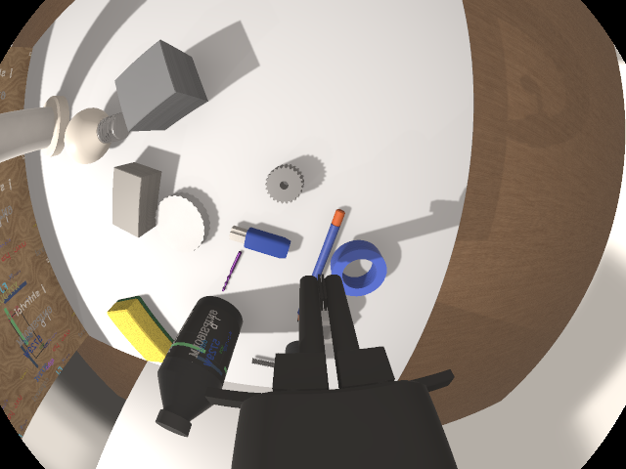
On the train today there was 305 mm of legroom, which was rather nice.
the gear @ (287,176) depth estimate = 160 mm.
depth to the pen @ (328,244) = 194 mm.
